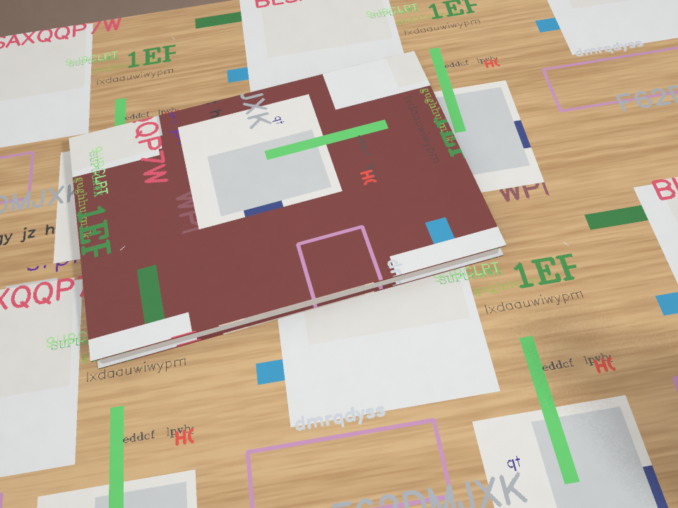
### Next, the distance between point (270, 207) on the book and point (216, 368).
approx. 0.075 m

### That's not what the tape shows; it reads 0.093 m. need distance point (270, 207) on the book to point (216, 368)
0.093 m

